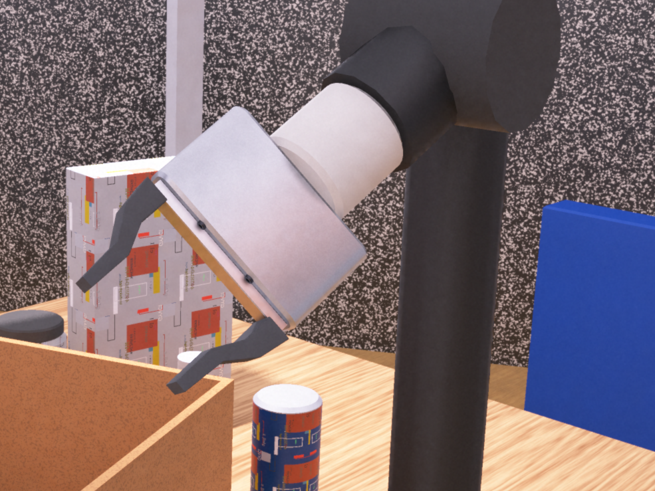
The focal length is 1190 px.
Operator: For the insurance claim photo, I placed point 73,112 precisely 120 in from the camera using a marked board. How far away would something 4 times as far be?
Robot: 480 in
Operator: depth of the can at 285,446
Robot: 32.3 in
